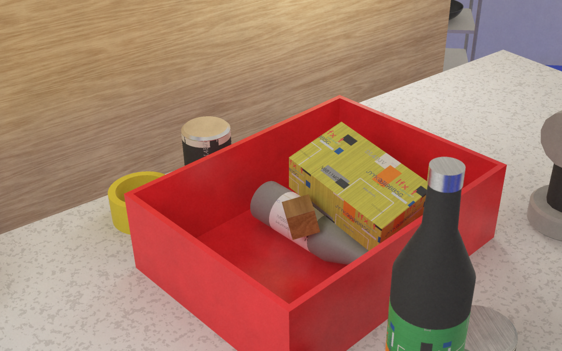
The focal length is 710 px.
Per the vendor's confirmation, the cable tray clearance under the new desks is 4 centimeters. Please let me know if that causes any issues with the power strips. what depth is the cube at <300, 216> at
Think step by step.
Real size ≈ 3.7 cm
Edge pixels: (287, 221), (314, 212)
Size in pixels = √((314 − 287)² + (221 − 212)²) = 28 px
Distance from the camera = focal length × real size ÷ size in pixels = 710 × 3.7 ÷ 28 = 93.8 cm
